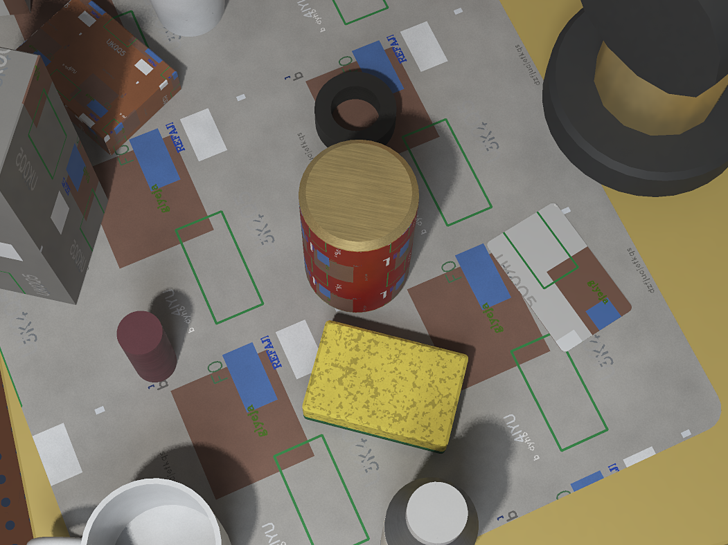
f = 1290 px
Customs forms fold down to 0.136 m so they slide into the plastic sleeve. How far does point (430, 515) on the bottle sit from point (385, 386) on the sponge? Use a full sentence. Measured point to point, point (385, 386) on the sponge and point (430, 515) on the bottle are 0.144 m apart.
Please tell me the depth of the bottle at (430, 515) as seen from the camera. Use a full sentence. The distance between the lens and the bottle at (430, 515) is 0.632 m.
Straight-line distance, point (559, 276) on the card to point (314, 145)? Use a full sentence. Measured in 3D, the distance from point (559, 276) on the card to point (314, 145) is 0.18 m.
